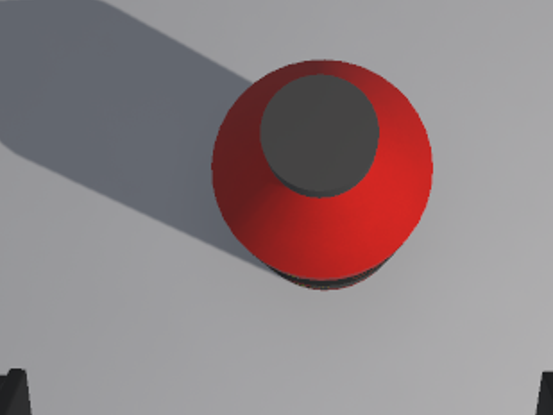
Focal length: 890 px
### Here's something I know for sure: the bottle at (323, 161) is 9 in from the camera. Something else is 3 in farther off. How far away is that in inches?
12

